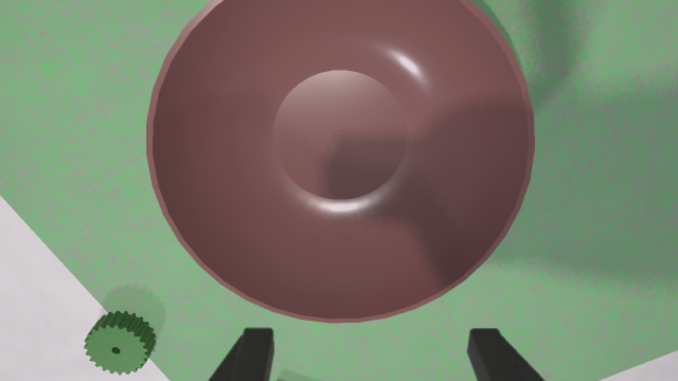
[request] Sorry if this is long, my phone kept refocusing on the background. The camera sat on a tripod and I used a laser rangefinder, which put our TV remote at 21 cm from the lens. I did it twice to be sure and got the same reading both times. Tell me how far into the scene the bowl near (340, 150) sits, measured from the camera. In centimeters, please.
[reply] 27.3 cm
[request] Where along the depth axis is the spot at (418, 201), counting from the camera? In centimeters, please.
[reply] 27.7 cm
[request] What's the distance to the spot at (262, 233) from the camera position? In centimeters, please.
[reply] 27.5 cm
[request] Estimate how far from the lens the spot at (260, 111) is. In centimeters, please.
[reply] 26.2 cm
